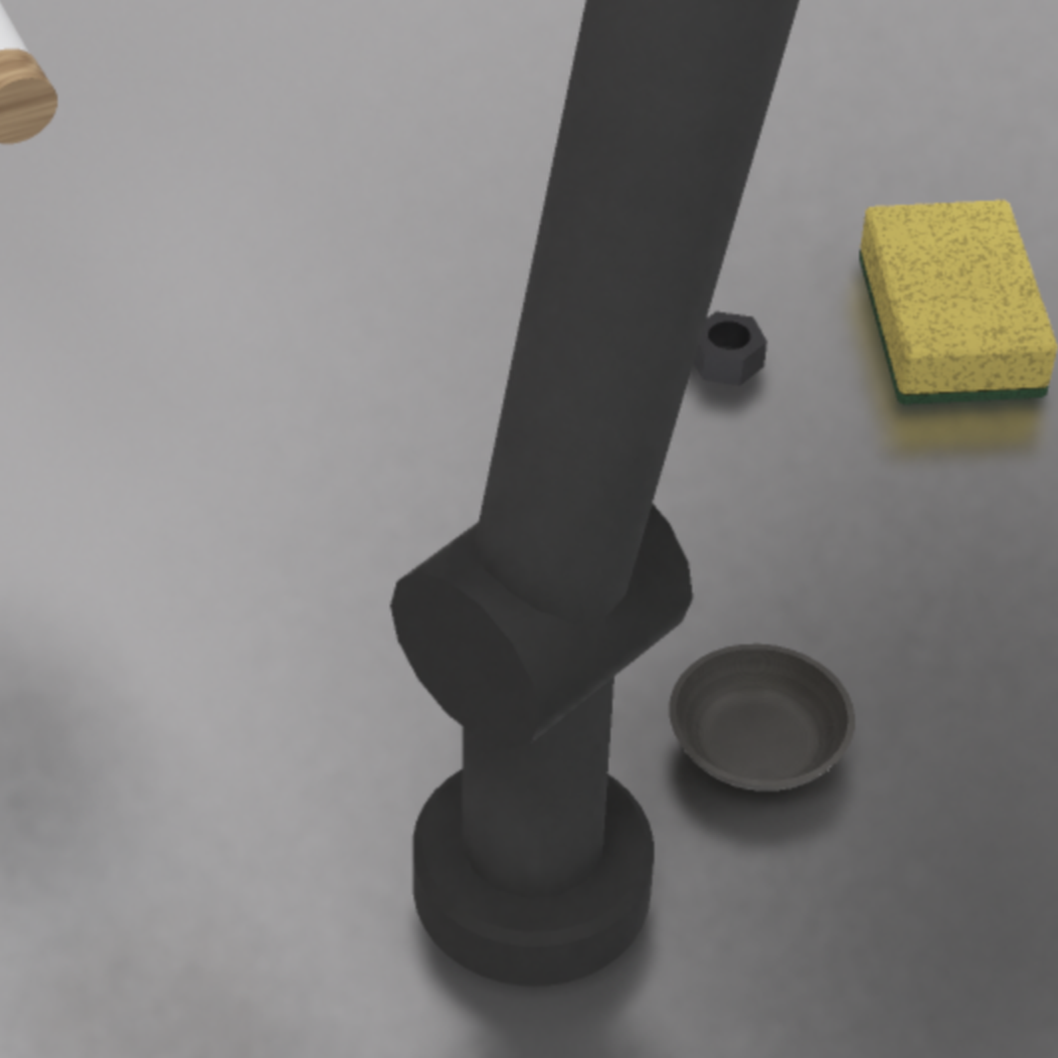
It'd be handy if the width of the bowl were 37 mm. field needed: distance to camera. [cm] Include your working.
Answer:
Physical size ≈ 7.7 cm
Opposite edges: (671, 717), (854, 717)
Size in the image = 854 - 671 = 183 px
Focal length ≈ 2600 px
Depth = focal length * physical size / size in the image = 2600 * 7.7 / 183 = 109.4 cm
